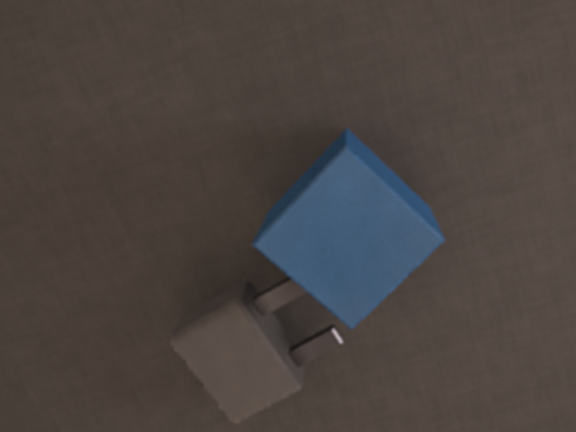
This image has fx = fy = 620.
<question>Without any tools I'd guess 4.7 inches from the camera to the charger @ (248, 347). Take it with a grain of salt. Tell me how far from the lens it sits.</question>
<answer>I'd estimate 7.9 inches.</answer>
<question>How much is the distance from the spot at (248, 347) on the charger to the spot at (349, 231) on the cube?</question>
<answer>Around 2.3 inches.</answer>
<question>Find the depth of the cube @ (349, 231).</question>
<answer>Roughly 6.7 inches from the viewpoint.</answer>
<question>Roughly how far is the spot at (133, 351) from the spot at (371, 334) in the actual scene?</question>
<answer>~3.3 inches</answer>
